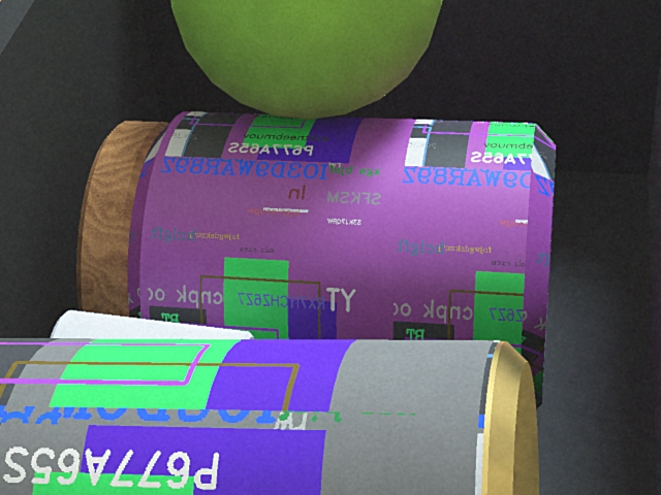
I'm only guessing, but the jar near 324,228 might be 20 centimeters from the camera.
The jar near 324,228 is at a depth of 36 centimeters.
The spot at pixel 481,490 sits 24 centimeters from the camera.
